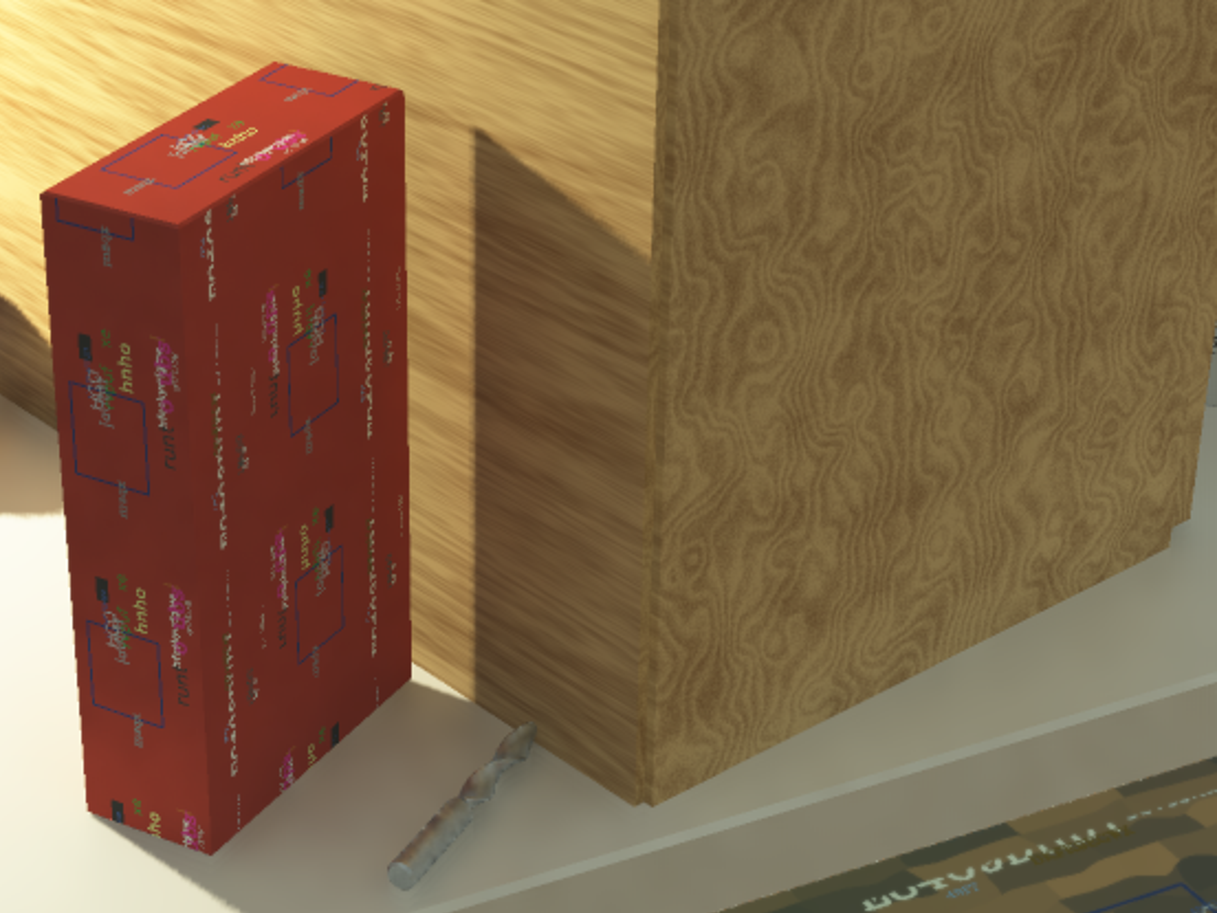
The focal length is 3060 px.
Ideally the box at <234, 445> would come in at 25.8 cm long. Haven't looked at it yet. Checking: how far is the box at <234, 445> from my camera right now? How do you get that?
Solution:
Actual span ≈ 19.0 cm
Endpoints: (221, 92), (233, 835)
Span in pixels = √((233 − 221)² + (835 − 92)²) = 743 px
Distance from the camera = focal length × actual span ÷ span in pixels = 3060 × 19.0 ÷ 743 = 78.3 cm
